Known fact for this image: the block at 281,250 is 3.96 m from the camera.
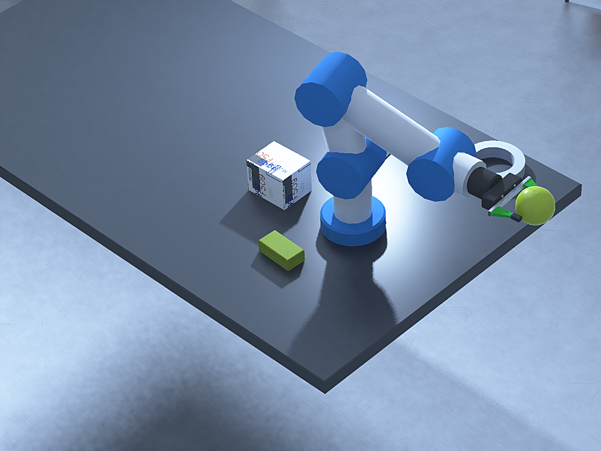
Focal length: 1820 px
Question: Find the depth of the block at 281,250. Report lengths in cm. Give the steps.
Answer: Distance: about 396.0 cm (from the question)
Answer: 396.0 cm
